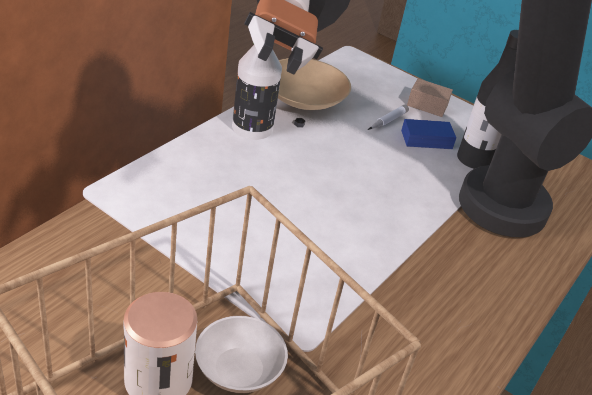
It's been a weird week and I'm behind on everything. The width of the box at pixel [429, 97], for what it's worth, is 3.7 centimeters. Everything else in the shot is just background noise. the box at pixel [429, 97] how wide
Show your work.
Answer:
Physical size ~ 3.7 cm, as given
There's nothing to calculate: the width is 3.7 cm.
